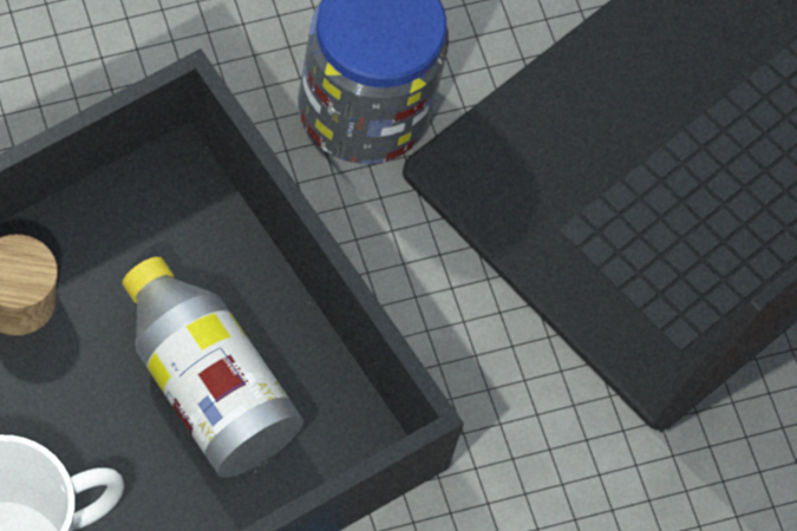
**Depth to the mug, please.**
1.99 m

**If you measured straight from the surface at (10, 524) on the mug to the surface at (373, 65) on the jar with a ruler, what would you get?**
0.36 m

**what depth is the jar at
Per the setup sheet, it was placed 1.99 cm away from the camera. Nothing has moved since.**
About 1.99 m, going by the photo. Is 1.99 cm a typo?

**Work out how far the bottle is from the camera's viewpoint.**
1.97 m

